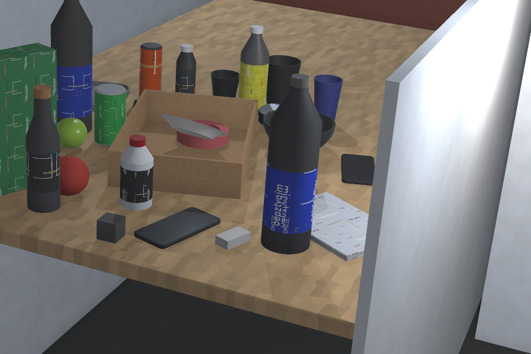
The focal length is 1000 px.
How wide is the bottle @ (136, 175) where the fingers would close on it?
Approx. 0.06m
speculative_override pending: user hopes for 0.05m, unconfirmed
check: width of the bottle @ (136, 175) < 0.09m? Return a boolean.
True
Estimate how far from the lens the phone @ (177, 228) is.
Approx. 1.79m
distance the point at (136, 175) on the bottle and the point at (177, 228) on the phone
Approx. 0.13m
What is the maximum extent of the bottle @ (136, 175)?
Approx. 0.14m
